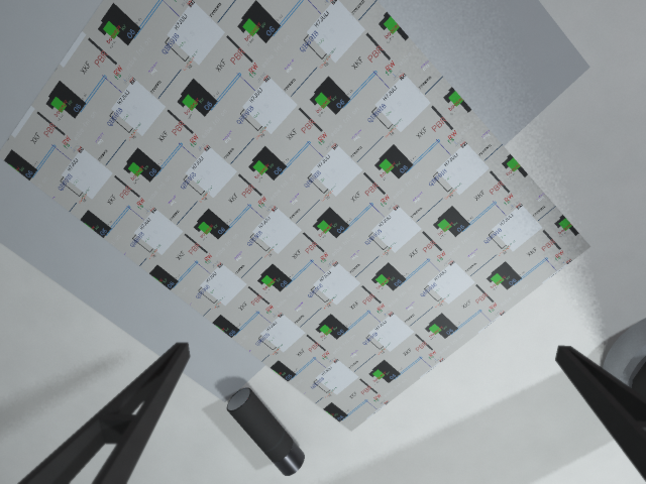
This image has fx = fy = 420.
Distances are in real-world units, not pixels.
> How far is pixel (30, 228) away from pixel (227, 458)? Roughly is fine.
roughly 22 cm
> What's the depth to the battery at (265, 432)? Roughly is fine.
It's 29 cm away.
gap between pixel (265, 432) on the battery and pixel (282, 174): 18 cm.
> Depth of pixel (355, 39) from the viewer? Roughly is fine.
That's 22 cm.
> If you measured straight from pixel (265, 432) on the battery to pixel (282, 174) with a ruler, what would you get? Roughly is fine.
It comes to 18 cm.
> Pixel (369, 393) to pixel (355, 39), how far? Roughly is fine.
It comes to 23 cm.
